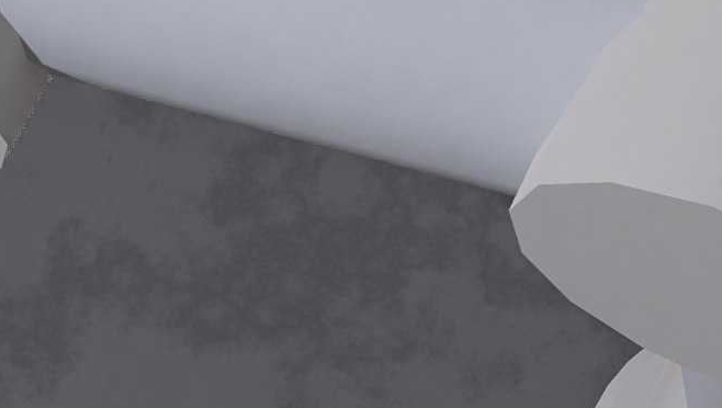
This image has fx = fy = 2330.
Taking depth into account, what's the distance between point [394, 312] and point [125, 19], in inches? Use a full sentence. Taking depth into account, point [394, 312] and point [125, 19] are 11 inches apart.
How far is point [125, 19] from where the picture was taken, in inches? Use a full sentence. Point [125, 19] has a depth from the camera of 18.4 inches.
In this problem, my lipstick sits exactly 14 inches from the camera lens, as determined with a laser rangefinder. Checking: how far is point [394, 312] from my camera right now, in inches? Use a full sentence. Point [394, 312] sits 28.8 inches from the camera.
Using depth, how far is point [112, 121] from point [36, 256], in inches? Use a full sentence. The vector from point [112, 121] to point [36, 256] has a length of 2 inches.
